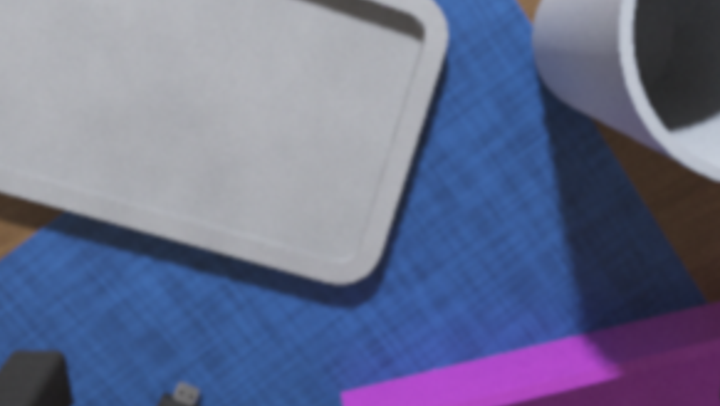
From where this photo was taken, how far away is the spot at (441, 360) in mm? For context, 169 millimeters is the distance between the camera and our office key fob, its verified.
334 millimeters
